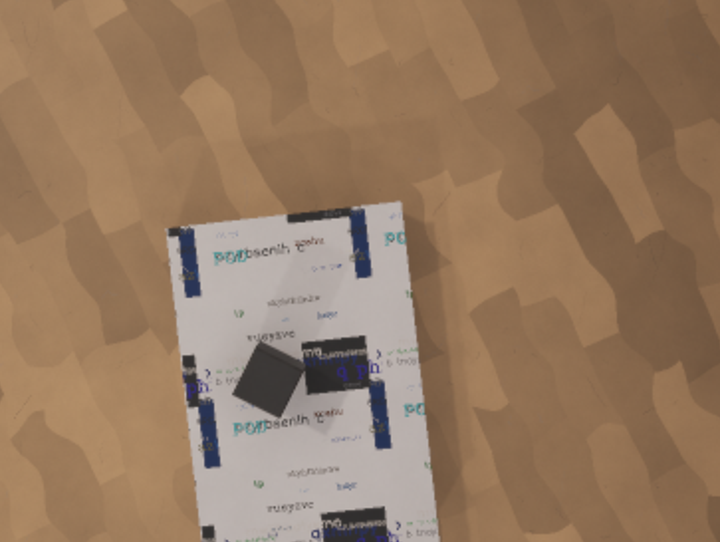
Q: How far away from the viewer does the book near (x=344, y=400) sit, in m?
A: 0.385
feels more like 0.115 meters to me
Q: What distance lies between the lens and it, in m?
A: 0.385
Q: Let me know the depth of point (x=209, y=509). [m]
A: 0.382
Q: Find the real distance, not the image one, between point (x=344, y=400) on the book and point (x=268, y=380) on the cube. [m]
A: 0.05
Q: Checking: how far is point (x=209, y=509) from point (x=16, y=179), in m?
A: 0.217
